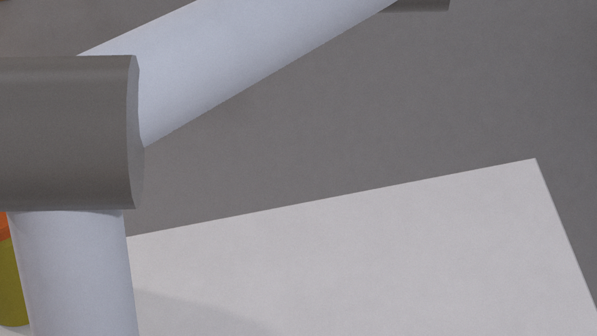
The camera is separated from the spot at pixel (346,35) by 94 inches.
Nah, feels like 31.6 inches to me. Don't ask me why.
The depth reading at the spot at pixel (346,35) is 94 inches.
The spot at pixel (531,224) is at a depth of 49.4 inches.
